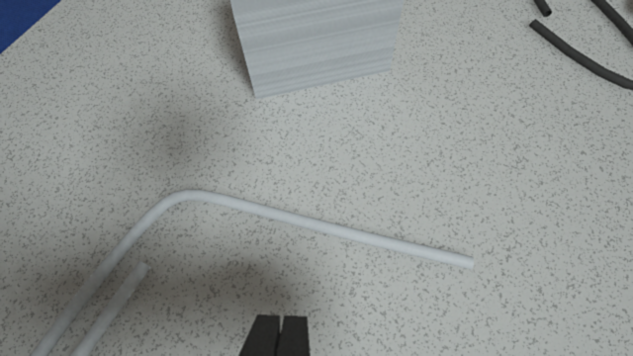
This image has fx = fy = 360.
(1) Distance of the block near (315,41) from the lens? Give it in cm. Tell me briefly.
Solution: The block near (315,41) is at a depth of 20 centimeters.
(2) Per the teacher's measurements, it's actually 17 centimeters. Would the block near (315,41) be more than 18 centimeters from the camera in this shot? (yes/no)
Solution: No.
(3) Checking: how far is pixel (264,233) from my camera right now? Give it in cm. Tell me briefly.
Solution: The distance from the camera to pixel (264,233) is 16 centimeters.
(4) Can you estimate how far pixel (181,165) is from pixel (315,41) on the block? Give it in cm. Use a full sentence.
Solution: Measured point to point, pixel (315,41) on the block and pixel (181,165) are 9 centimeters apart.
